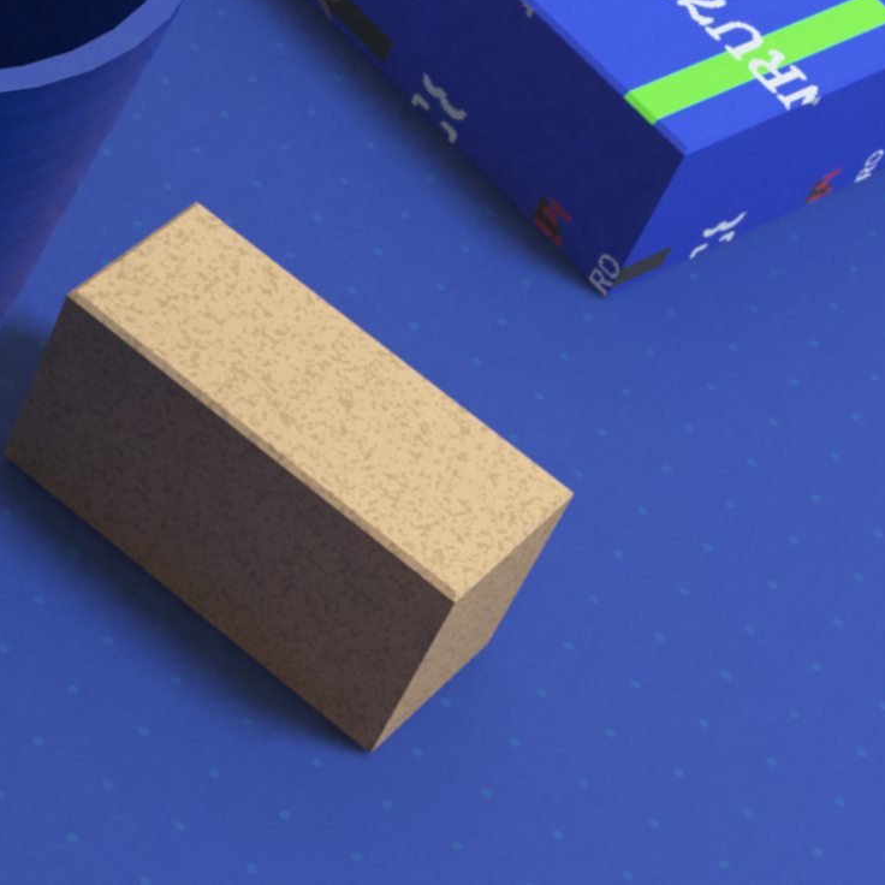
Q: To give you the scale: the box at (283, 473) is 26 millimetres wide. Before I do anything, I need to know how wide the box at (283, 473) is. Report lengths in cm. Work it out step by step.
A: True size ≈ 2.6 cm (given)
There's nothing to calculate: the width is 2.6 cm.
